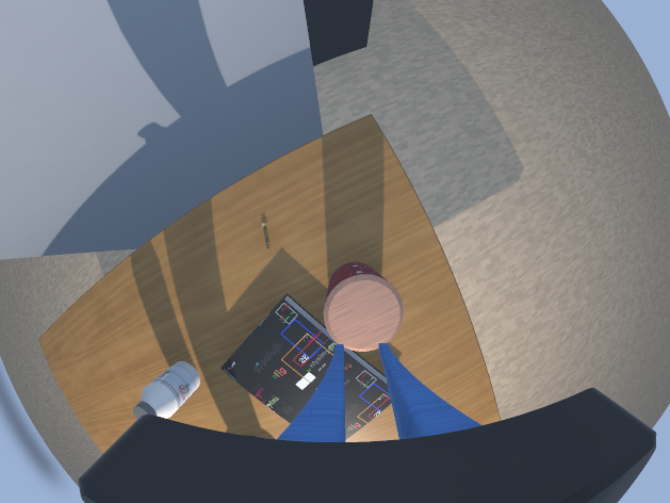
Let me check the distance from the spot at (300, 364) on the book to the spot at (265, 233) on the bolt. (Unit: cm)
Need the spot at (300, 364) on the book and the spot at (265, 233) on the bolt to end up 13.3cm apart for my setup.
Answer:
About 16.7 centimetres apart.
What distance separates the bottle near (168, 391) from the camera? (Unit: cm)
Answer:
It's 26.5 centimetres away.
